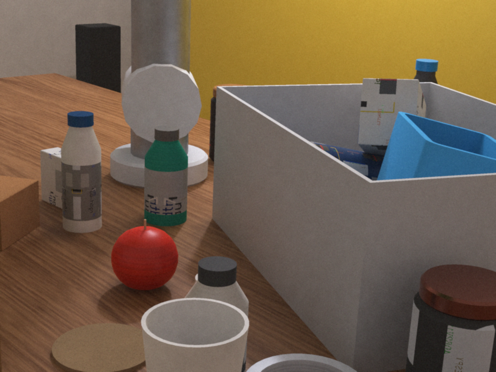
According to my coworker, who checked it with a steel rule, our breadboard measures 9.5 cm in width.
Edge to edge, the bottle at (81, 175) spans 4.5 cm.
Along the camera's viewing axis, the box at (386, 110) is 89.7 cm out.
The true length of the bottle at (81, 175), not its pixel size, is 14.4 cm.
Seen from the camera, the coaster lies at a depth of 70 cm.
